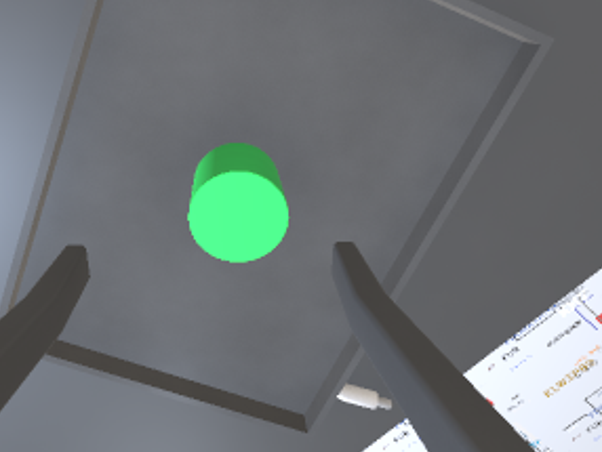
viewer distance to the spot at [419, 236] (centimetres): 26.4
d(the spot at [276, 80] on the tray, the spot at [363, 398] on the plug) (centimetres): 19.4
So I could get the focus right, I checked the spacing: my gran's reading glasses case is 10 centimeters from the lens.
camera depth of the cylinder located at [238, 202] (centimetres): 20.6
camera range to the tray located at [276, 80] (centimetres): 22.6
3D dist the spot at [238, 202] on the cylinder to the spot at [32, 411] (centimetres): 20.7
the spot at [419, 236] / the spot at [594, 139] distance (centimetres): 9.8
